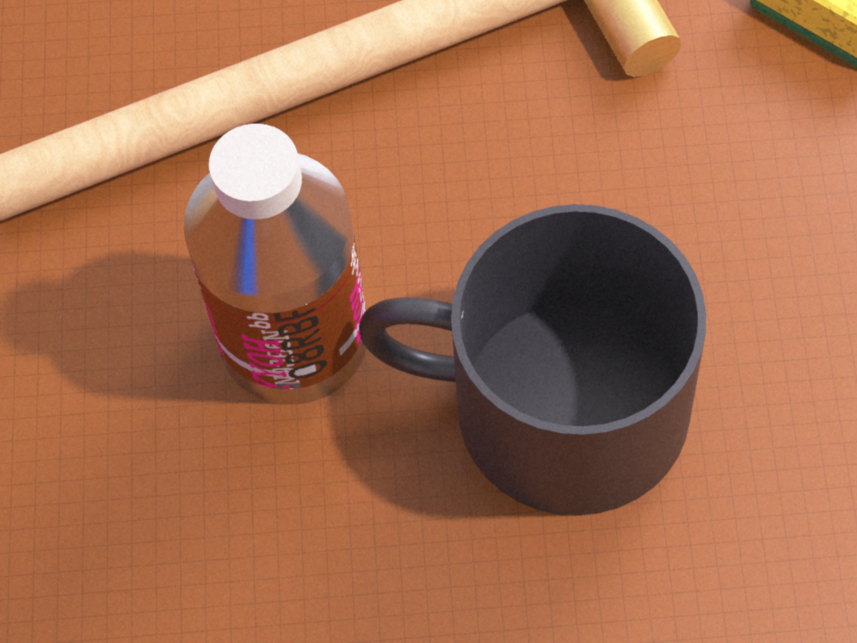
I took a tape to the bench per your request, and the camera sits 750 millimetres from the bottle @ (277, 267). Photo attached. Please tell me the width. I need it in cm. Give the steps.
Distance ≈ 75.0 cm (as stated)
Endpoints: (196, 277), (355, 250)
Span in the image = √((355 − 196)² + (277 − 250)²) = 161 px
Focal length ≈ 2100 px
Physical span = distance × span in the image / focal length = 75.0 × 161 / 2100 = 5.8 cm
